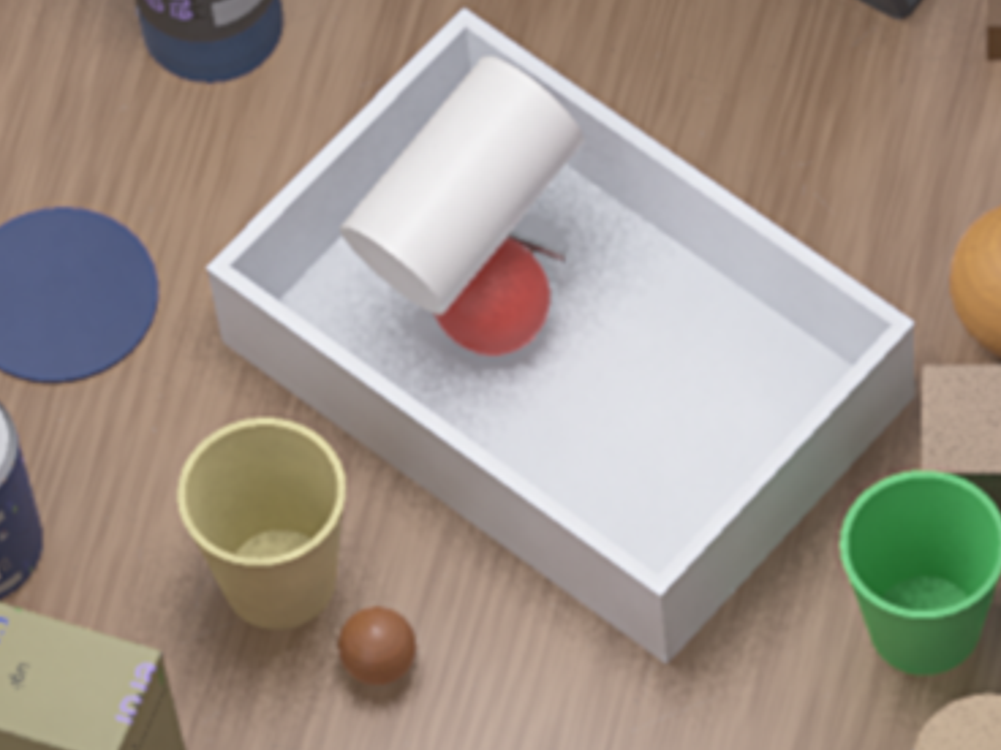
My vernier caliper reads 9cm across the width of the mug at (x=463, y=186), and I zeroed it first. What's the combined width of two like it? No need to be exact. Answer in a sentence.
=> Going by the figure you gave, it's 18cm.
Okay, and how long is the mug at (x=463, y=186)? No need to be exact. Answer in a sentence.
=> It's 17cm long.
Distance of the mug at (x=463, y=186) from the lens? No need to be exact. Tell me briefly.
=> 438cm from the camera.
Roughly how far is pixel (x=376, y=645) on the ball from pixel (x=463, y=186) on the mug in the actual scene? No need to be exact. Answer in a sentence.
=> I get 32cm.
